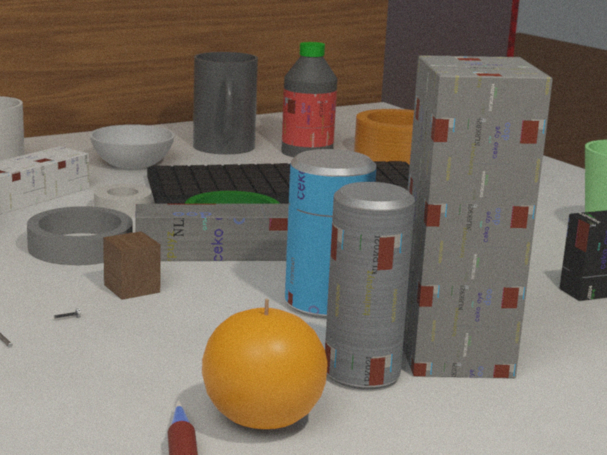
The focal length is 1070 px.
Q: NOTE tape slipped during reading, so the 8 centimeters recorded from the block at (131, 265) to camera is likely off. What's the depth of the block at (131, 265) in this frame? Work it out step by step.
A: Physical size ≈ 4.7 cm
Opposite edges: (104, 266), (160, 265)
Size in pixels = √((160 − 104)² + (266 − 265)²) = 56 px
Distance = focal length × physical size / size in pixels = 1070 × 4.7 / 56 = 89.8 cm
